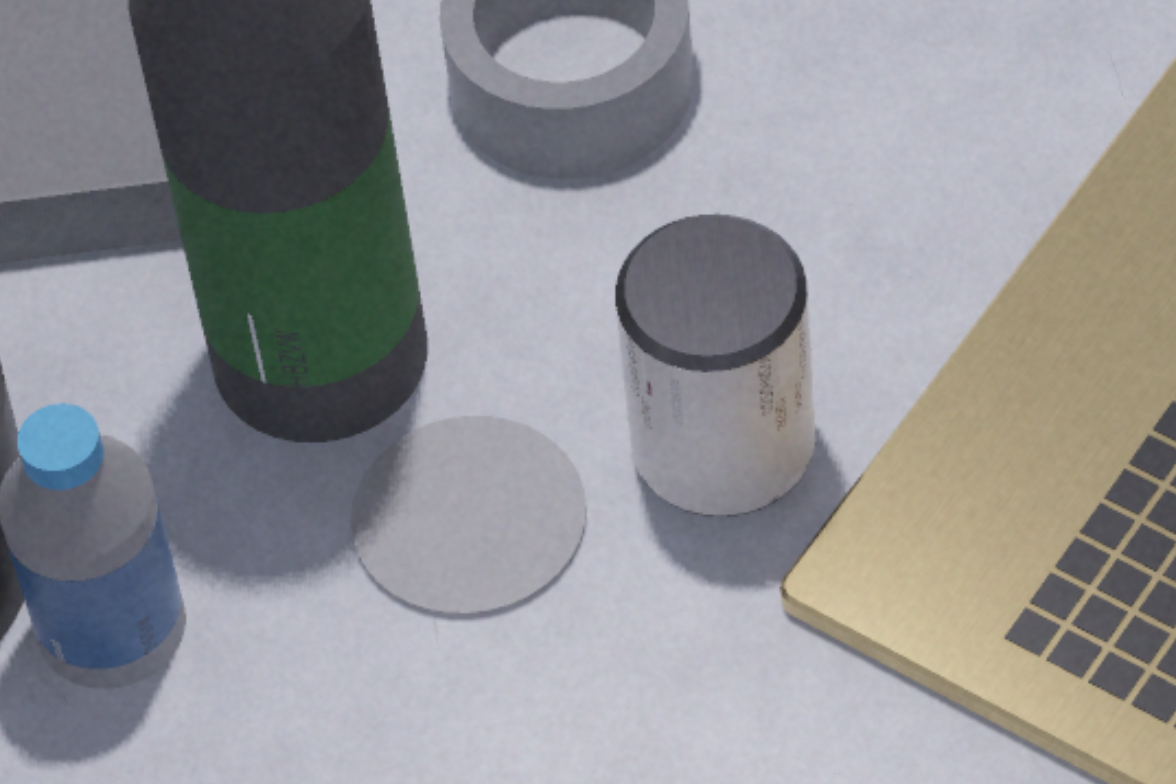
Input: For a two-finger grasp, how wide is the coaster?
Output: 0.09 m
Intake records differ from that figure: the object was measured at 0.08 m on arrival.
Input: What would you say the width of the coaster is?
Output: 0.08 m
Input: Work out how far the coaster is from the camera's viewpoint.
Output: 1.61 m
